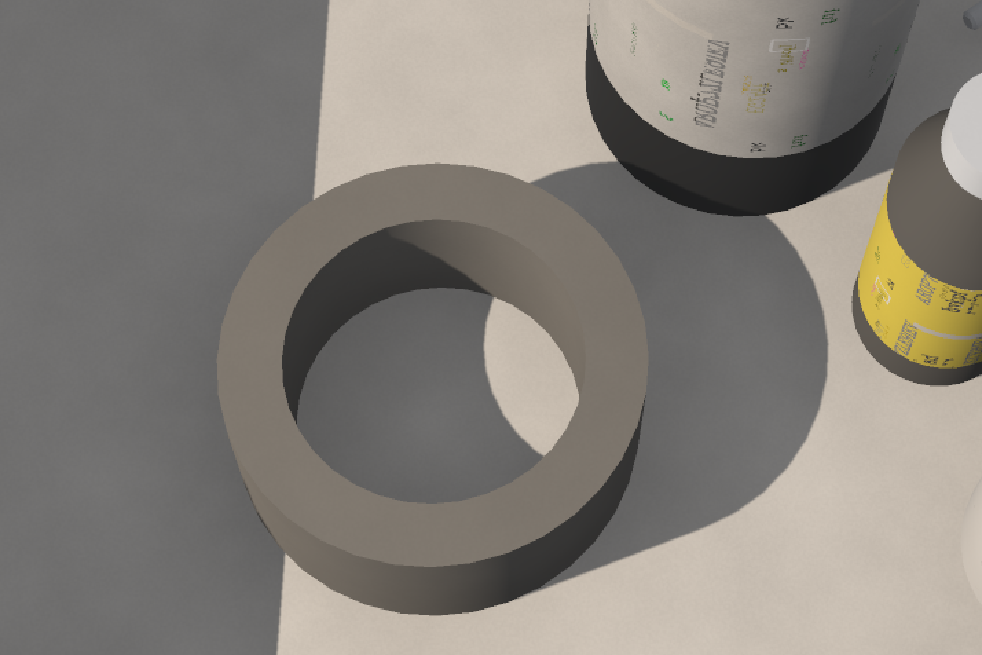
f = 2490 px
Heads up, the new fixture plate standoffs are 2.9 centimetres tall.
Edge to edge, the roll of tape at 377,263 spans 10.6 centimetres.
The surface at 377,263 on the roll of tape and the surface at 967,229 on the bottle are 16.2 centimetres apart.
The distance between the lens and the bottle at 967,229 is 60.6 centimetres.
